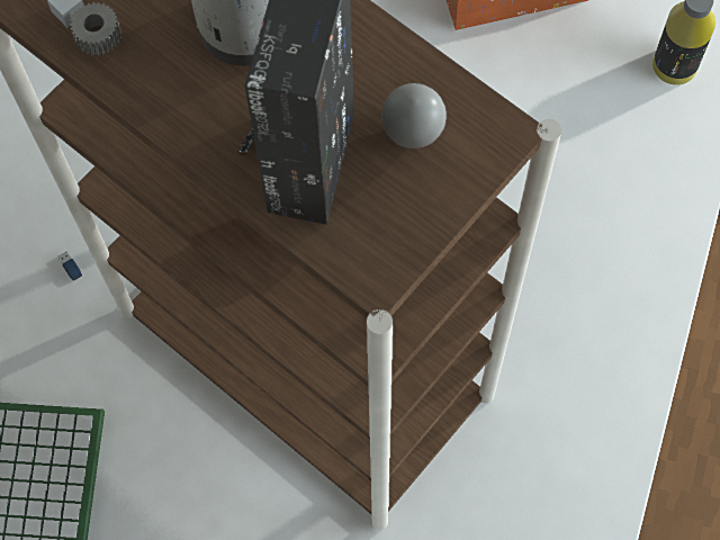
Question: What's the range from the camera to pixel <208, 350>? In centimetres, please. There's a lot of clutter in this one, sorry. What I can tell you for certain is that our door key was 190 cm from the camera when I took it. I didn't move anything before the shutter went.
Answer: 161

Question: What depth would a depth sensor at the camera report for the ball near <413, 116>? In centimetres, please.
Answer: 96

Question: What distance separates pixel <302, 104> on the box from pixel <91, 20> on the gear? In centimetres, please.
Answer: 27

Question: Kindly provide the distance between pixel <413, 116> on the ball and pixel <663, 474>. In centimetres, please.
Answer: 164

